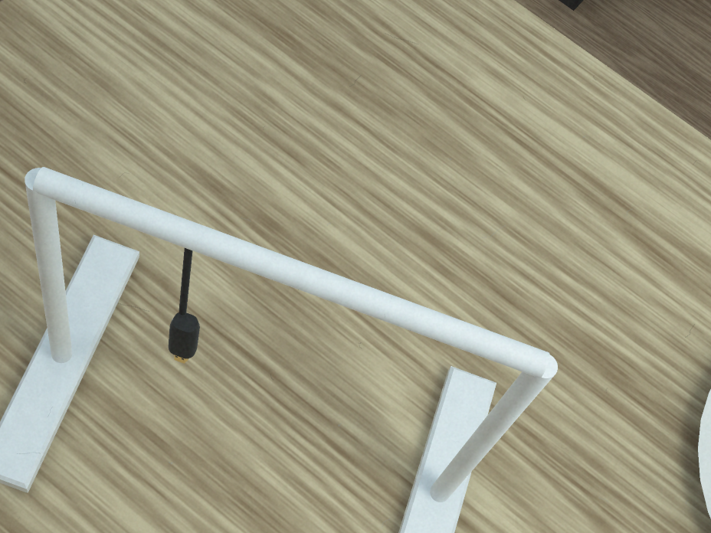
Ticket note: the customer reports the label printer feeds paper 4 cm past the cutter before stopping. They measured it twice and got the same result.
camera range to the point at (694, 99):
202 cm
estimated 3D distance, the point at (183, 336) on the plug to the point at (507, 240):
28 cm
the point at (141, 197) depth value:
76 cm
